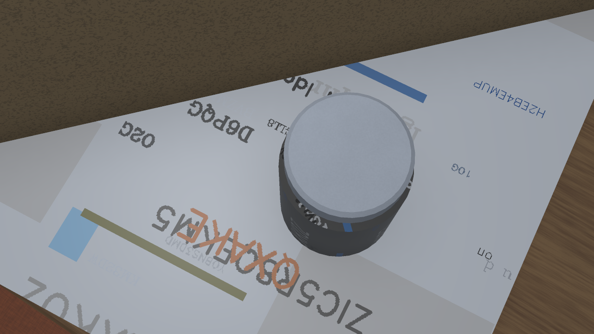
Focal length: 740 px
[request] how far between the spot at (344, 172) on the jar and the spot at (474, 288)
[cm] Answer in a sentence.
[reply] Going straight from the spot at (344, 172) on the jar to the spot at (474, 288) covers 12.7 centimeters.
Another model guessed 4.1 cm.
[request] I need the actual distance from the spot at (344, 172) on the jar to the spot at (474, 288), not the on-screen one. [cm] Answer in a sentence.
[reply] The 3D distance between the spot at (344, 172) on the jar and the spot at (474, 288) comes to 12.7 centimeters.
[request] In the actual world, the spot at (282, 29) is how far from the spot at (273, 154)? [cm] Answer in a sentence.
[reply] The vector from the spot at (282, 29) to the spot at (273, 154) has a length of 7.8 centimeters.
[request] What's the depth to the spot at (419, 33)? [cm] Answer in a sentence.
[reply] Measured from the camera, the spot at (419, 33) is 41.6 centimeters away.
